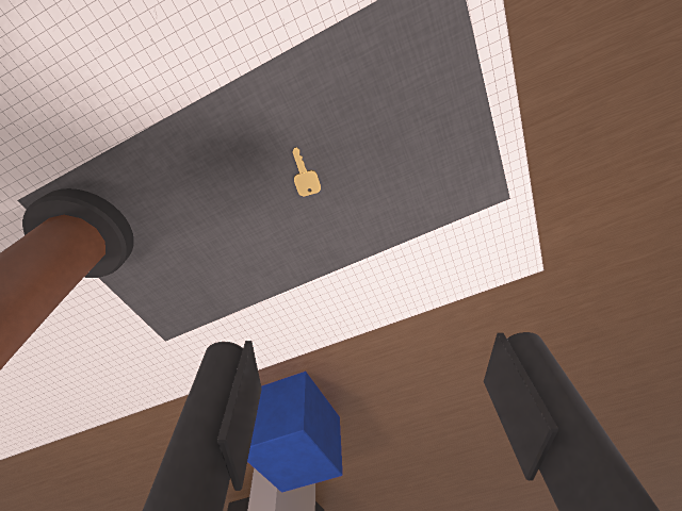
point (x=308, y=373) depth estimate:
178 cm
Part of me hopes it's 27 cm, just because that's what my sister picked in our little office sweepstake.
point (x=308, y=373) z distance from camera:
178 cm
